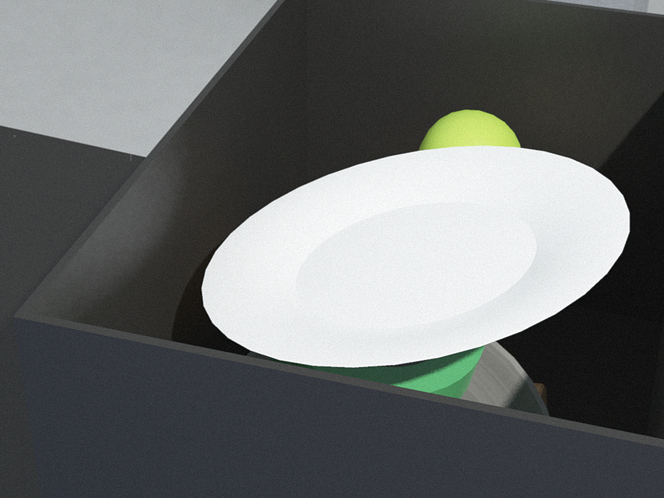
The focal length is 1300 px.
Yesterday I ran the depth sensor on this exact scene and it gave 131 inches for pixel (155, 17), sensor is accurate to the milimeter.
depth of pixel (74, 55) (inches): 124
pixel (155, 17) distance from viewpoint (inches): 131
